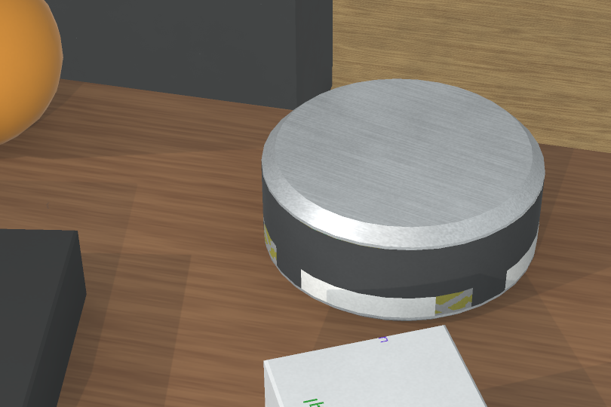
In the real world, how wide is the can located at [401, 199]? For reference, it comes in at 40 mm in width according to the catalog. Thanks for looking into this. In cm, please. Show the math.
Real span ≈ 4.0 cm (your figure)
So the width is 4.0 cm.
